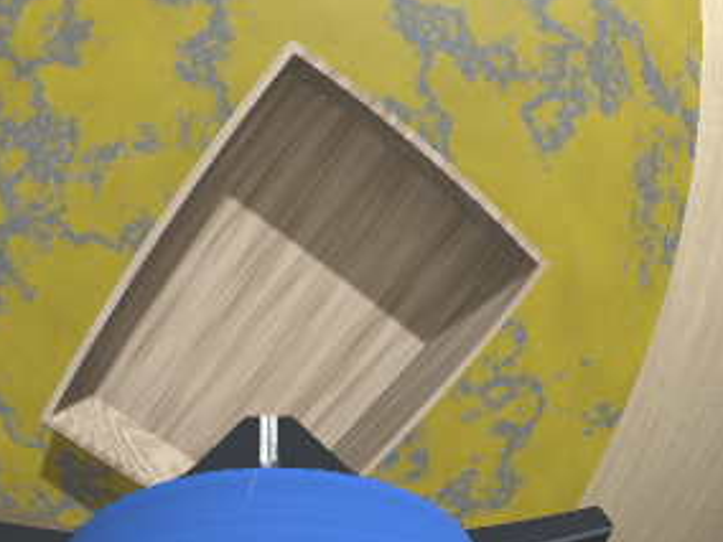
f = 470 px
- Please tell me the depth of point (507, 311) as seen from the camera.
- 28.8 cm
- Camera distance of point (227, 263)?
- 30.1 cm
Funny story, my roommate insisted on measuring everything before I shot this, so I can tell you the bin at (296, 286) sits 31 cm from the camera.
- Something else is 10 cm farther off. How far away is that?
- 41 cm
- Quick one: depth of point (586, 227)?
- 34.8 cm
